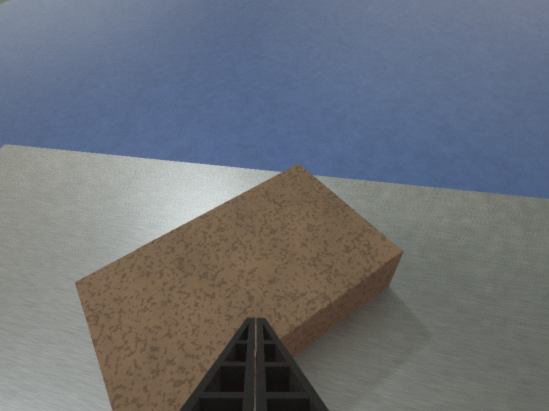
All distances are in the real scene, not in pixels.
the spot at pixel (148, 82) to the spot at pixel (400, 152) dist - 189 cm
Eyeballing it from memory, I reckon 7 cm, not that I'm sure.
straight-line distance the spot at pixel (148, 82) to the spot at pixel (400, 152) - 189 cm
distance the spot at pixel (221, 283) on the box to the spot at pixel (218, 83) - 235 cm
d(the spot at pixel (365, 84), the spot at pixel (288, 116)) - 62 cm
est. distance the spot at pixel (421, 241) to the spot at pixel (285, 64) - 242 cm
